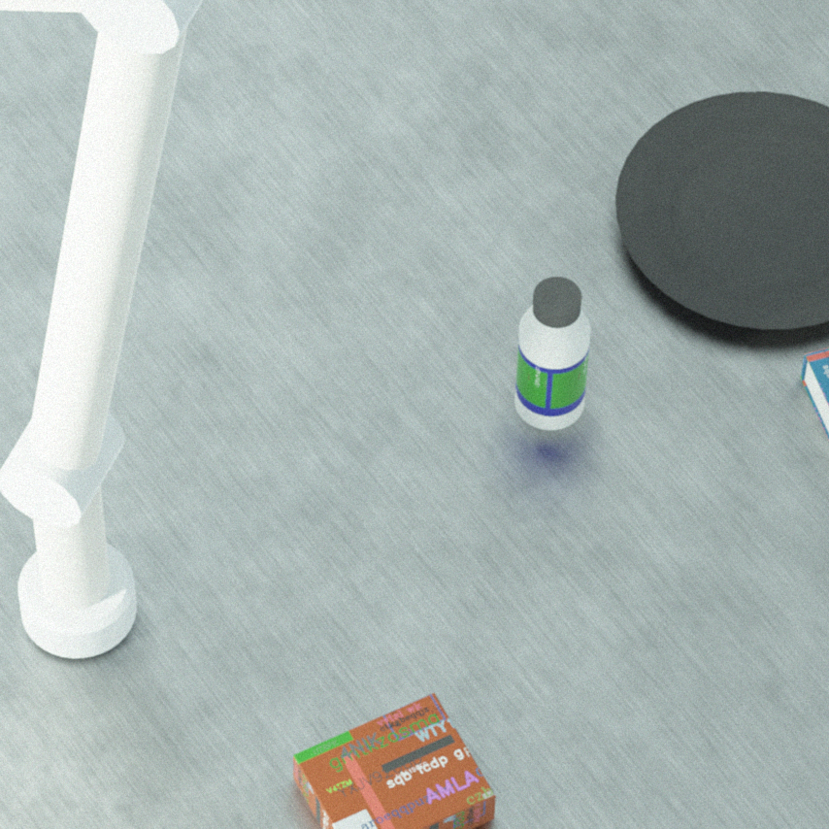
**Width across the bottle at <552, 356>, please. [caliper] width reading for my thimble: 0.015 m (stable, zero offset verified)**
0.04 m

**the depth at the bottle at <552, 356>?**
2.31 m

